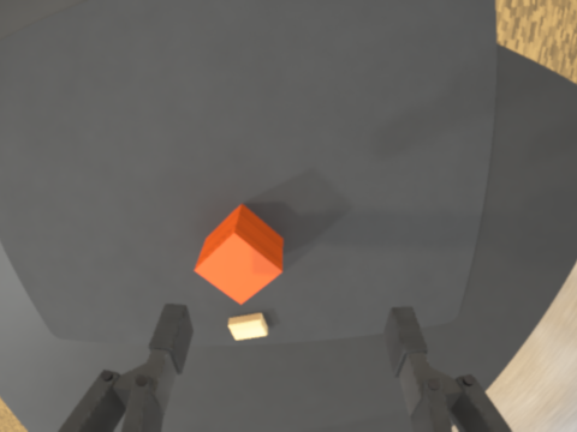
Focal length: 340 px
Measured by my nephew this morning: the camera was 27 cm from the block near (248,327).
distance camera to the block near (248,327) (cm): 27
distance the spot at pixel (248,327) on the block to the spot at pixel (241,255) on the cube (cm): 10
